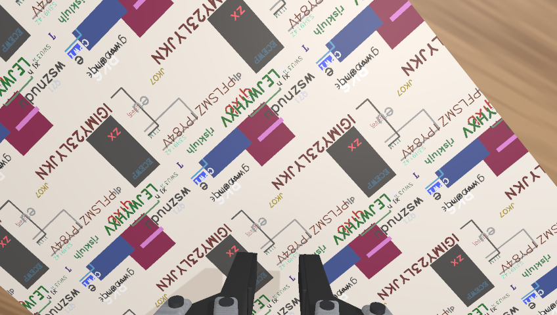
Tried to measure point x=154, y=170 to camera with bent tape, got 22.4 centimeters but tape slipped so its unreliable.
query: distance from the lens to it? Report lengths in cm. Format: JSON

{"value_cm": 16.6}

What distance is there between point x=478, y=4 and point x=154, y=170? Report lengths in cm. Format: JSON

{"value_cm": 14.5}

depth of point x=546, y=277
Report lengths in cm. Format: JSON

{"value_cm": 17.6}

